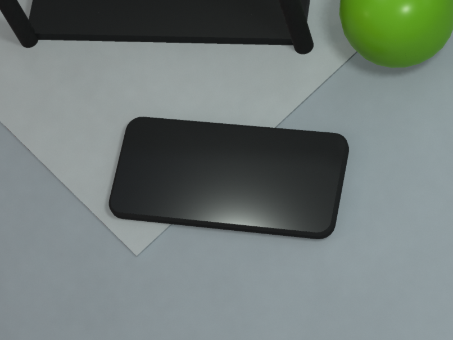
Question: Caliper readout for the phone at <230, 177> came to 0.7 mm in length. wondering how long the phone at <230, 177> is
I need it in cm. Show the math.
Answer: 0.7 mm can't be right, so I'll go by the picture.
Depth ≈ 113.4 cm
Opposite edges: (117, 164), (342, 187)
Size in pixels = √((342 - 117)² + (187 - 164)²) = 226 px
Focal length ≈ 1690 px
Real size = depth · size in pixels / focal length = 113.4 · 226 / 1690 = 15.2 cm
